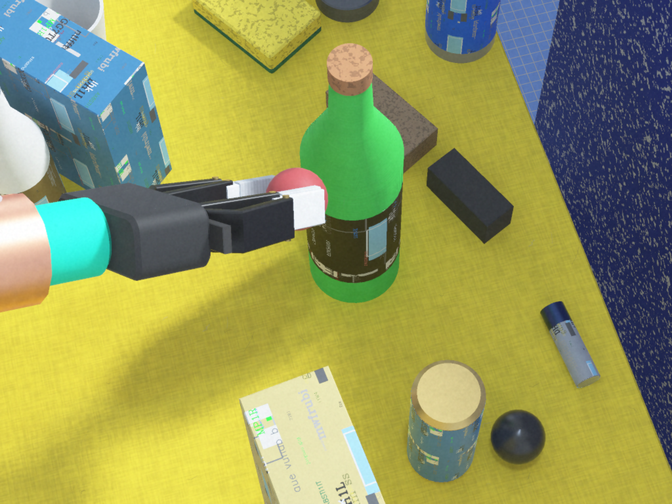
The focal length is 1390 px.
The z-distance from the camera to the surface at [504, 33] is 82.4 in.
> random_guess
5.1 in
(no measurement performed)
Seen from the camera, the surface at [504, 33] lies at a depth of 82.4 in.
